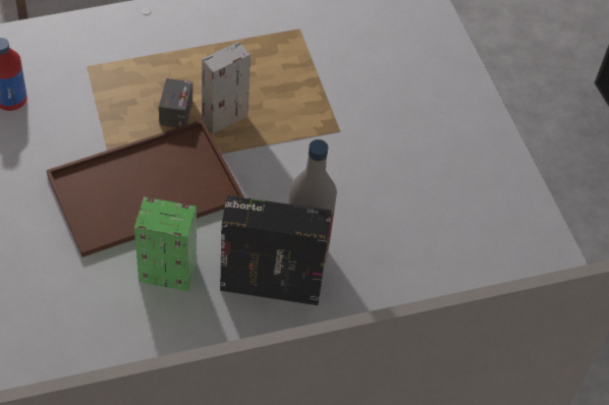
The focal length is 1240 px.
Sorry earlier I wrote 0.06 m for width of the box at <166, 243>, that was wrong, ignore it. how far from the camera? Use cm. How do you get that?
Real size ≈ 9.8 cm
Edges: (135, 244), (196, 244)
Size in pixels = 196 - 135 = 61 px
Distance = focal length · real size / size in pixels = 1240 · 9.8 / 61 = 199.2 cm
